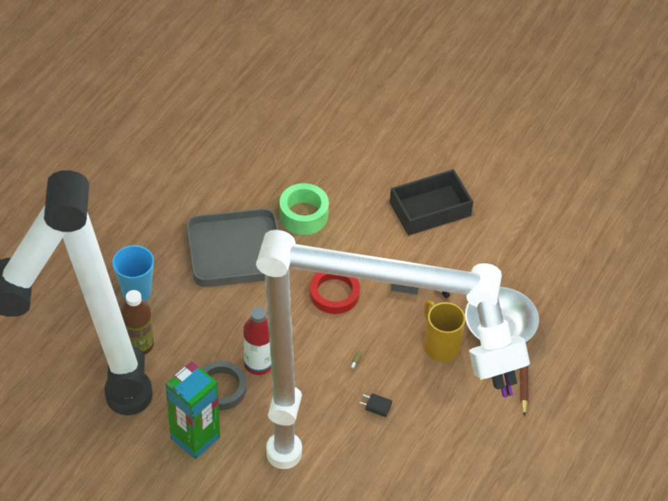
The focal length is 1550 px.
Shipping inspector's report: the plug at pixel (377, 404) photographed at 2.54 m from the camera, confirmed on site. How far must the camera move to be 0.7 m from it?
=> 1.84 m
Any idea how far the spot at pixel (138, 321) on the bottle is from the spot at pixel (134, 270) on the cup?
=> around 0.17 m
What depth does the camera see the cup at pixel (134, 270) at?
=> around 2.67 m
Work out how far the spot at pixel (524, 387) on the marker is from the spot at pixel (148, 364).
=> around 0.63 m
